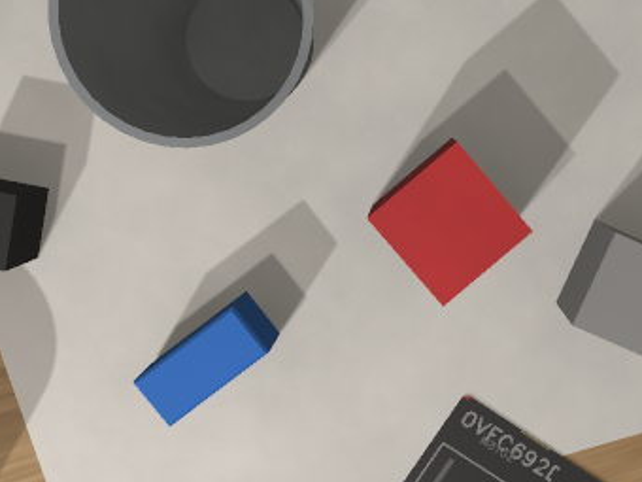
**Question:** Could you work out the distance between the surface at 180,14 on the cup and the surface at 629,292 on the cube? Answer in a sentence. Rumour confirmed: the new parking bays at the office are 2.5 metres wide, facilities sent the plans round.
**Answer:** A straight line from the surface at 180,14 on the cup to the surface at 629,292 on the cube would be 0.207 metres long.

